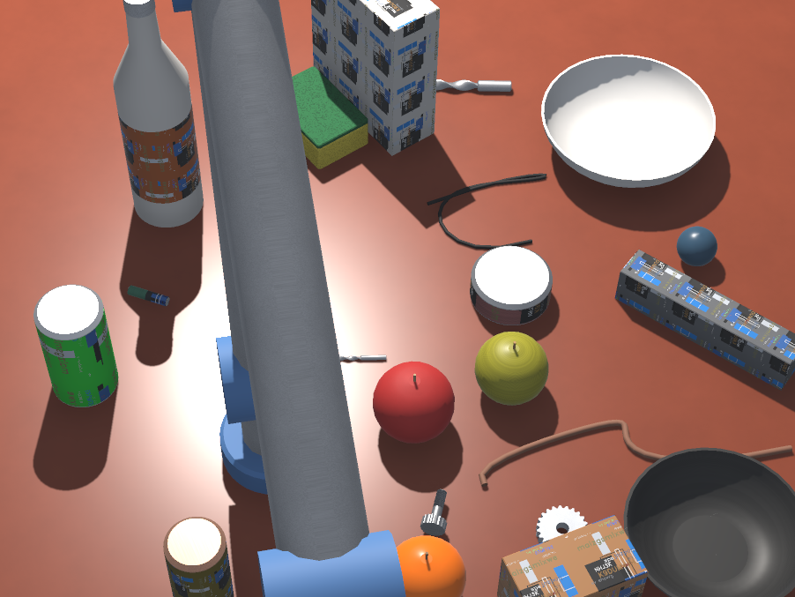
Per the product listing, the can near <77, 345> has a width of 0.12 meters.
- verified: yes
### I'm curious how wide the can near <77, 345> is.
The can near <77, 345> measures 0.12 meters across.

